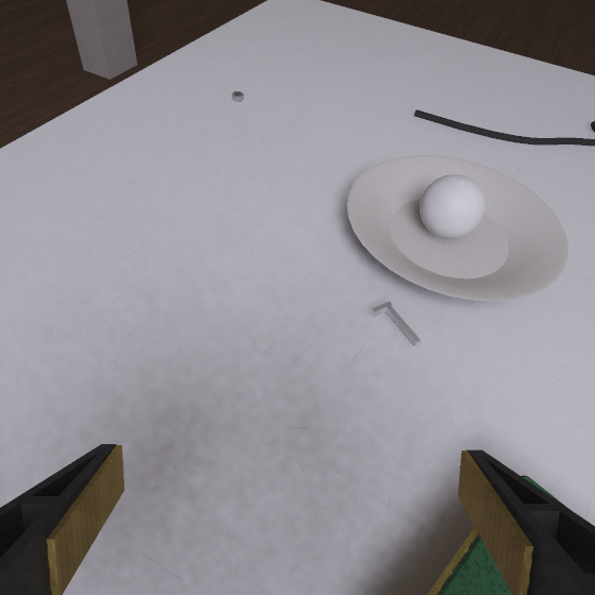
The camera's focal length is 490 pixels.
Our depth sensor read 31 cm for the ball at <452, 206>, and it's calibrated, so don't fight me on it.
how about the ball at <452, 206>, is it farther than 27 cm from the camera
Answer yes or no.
yes

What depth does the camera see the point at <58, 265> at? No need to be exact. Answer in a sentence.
The distance from the camera to the point at <58, 265> is 30 cm.

